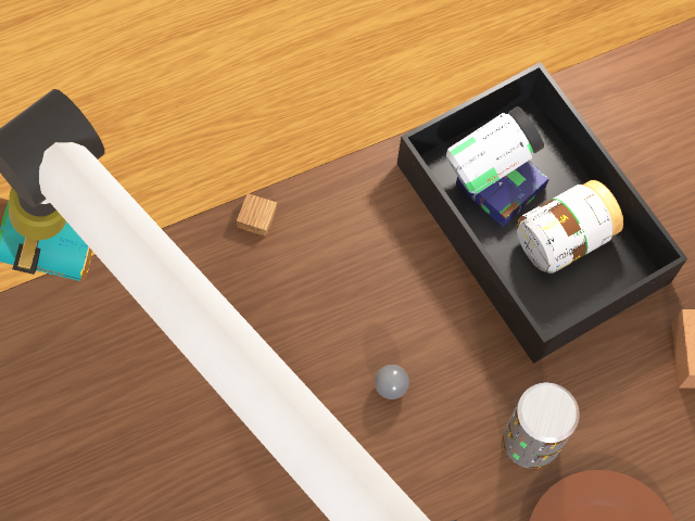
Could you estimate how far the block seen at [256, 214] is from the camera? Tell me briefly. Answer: Estimated at 66 inches.
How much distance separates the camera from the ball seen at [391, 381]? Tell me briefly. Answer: Close to 62.3 inches.
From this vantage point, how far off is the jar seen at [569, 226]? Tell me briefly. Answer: Around 63.8 inches.
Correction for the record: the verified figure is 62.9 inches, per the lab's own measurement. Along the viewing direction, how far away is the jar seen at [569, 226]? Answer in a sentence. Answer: The depth is 62.9 inches.
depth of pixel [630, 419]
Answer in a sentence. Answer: The camera is 62.7 inches from pixel [630, 419].
